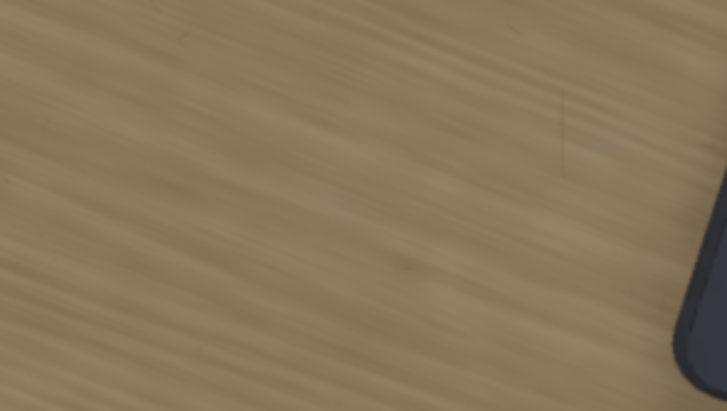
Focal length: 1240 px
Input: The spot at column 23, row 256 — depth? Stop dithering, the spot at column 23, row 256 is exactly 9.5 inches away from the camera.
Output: 9.5 inches
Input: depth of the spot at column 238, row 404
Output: about 9.4 inches
